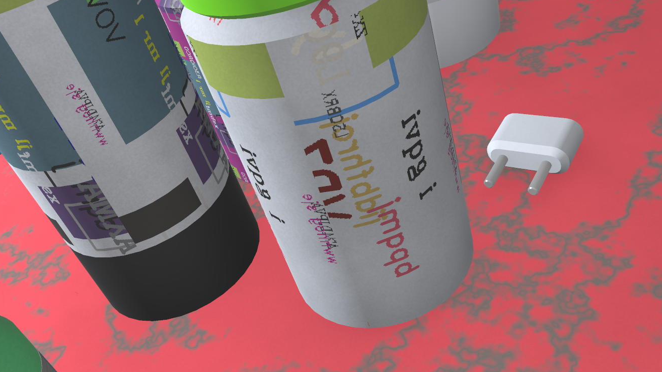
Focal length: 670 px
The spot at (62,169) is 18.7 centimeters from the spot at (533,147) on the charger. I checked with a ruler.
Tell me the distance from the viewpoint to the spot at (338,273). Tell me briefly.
The depth is 22.8 centimeters.
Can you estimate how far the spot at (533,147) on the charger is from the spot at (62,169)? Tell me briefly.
I'll go with the given 18.7 centimeters.
